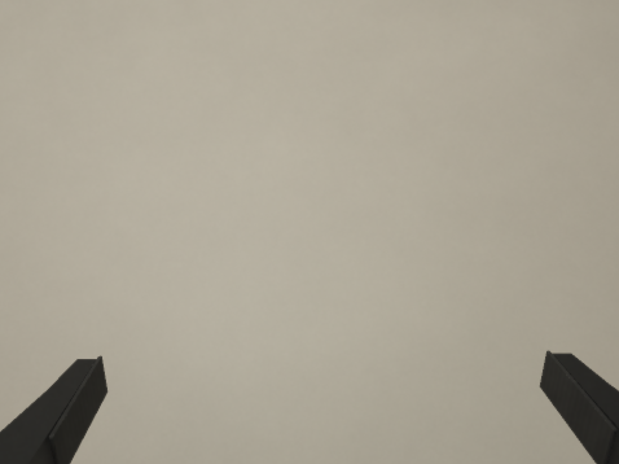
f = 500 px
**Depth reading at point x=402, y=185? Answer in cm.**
22 centimeters

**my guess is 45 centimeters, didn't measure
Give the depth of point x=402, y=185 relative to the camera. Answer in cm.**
22 centimeters

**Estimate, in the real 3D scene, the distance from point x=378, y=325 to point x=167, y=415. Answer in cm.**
8 centimeters

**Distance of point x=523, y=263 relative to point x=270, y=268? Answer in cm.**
10 centimeters

